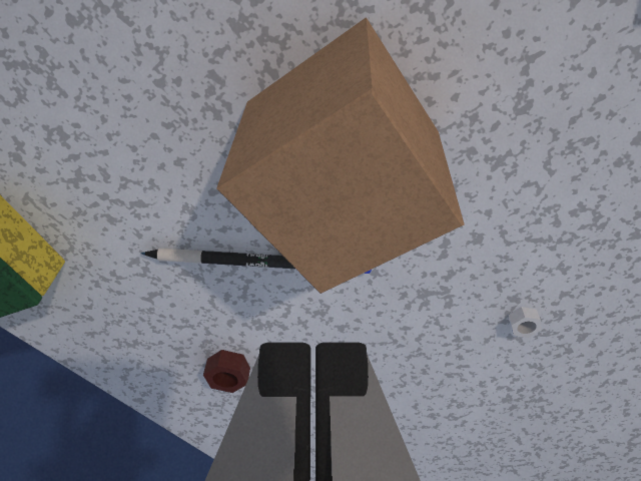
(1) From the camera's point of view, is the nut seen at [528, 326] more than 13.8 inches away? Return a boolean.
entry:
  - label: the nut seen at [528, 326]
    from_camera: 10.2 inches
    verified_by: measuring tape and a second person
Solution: False
